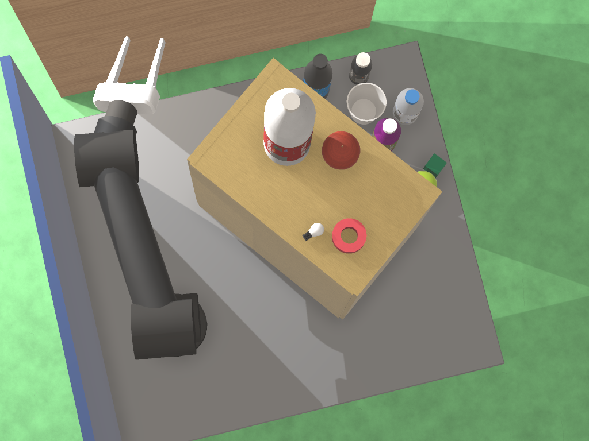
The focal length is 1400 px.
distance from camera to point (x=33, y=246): 3.72 metres
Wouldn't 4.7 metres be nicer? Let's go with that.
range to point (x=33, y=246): 3.72 metres
